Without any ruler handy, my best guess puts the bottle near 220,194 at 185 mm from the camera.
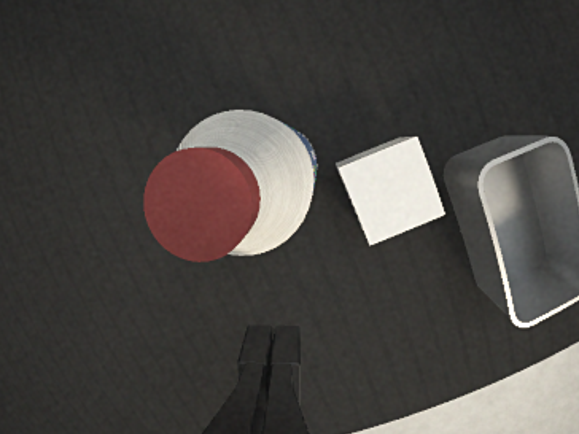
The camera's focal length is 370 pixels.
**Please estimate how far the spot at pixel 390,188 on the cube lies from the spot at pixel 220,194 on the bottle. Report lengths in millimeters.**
134

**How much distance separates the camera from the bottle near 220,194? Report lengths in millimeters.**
92

